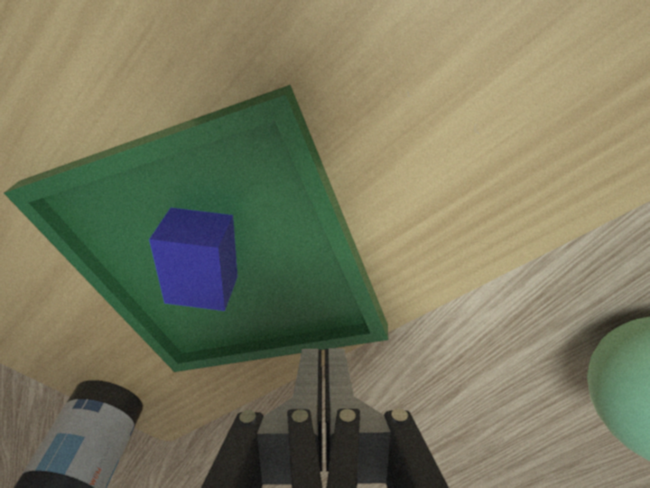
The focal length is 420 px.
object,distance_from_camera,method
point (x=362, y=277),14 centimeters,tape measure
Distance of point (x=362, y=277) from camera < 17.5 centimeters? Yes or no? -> yes
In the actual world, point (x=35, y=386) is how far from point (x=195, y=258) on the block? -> 16.7 centimeters
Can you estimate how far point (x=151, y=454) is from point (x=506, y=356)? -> 22.3 centimeters
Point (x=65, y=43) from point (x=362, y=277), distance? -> 10.6 centimeters
